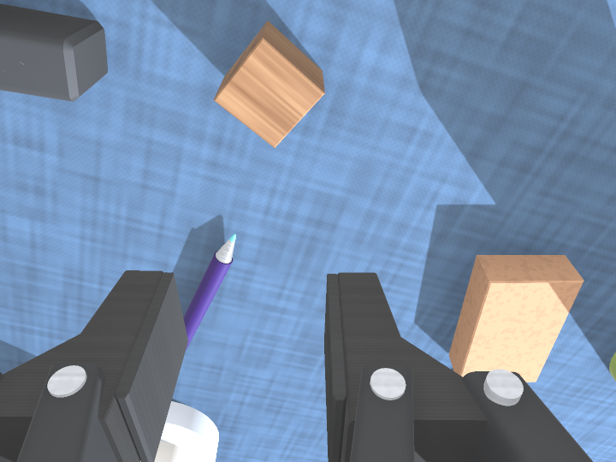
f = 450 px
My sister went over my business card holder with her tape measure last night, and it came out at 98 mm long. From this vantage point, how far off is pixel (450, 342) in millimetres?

300

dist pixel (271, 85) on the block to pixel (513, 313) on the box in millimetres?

182

